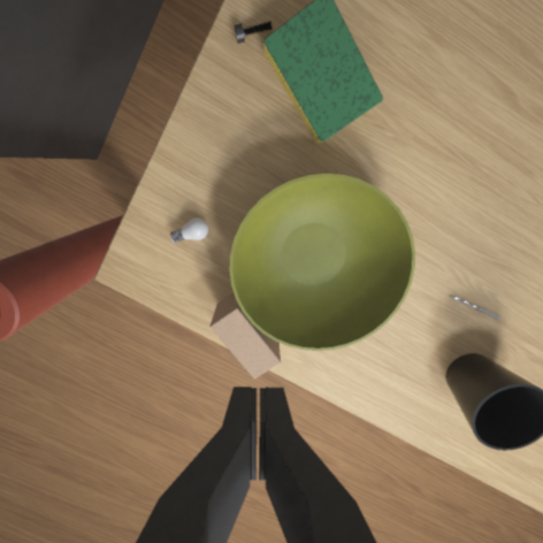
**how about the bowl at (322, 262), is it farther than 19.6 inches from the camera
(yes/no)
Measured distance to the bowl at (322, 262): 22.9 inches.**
yes

